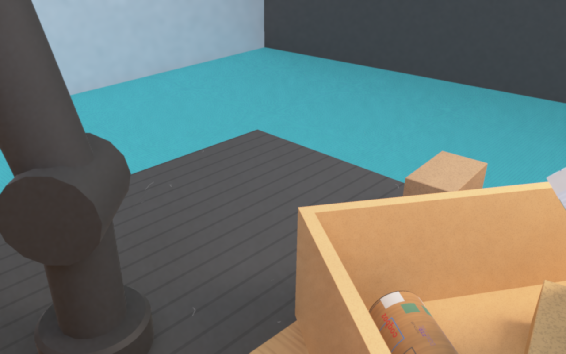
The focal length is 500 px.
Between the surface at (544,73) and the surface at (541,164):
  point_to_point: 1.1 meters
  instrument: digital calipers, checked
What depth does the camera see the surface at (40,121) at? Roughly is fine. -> The depth is 0.32 meters.
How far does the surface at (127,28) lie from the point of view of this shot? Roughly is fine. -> The depth is 3.29 meters.
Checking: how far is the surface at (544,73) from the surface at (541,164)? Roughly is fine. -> It comes to 1.1 meters.
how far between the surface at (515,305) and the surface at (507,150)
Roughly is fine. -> It comes to 2.12 meters.
